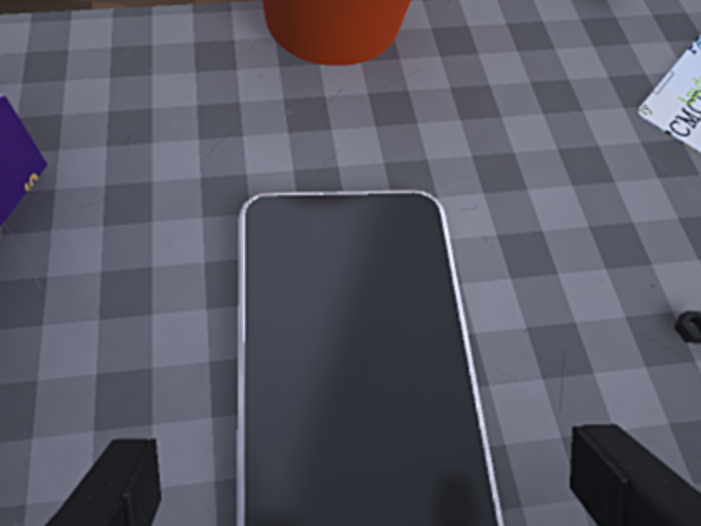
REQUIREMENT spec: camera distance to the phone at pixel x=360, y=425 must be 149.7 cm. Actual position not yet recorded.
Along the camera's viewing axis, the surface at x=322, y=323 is 18.4 cm out.
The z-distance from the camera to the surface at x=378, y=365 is 18.1 cm.
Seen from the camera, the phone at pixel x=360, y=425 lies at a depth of 17.2 cm.
